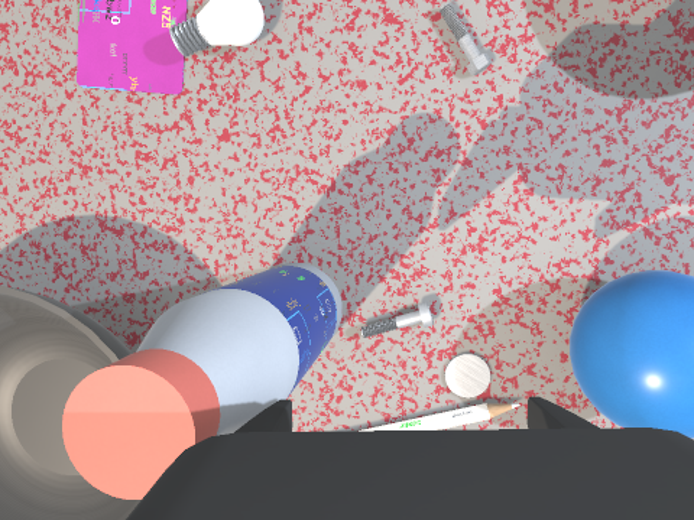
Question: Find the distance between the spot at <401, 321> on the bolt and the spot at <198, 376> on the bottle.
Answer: Measured point to point, the spot at <401, 321> on the bolt and the spot at <198, 376> on the bottle are 131 millimeters apart.

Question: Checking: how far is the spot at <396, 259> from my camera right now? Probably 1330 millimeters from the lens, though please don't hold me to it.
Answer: The spot at <396, 259> is at a depth of 241 millimeters.

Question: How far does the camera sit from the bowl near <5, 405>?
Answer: Seen from the camera, the bowl near <5, 405> lies at a depth of 276 millimeters.

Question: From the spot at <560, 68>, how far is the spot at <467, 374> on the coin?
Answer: The Euclidean distance from the spot at <467, 374> on the coin to the spot at <560, 68> measures 148 millimeters.

